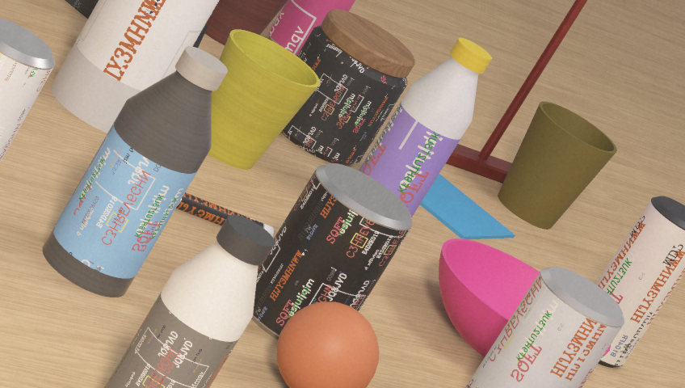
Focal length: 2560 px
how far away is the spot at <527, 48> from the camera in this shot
About 2.81 meters
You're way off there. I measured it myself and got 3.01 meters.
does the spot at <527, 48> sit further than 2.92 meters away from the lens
Yes
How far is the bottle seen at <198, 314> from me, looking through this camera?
About 1.51 meters
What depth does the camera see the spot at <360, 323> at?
About 1.73 meters
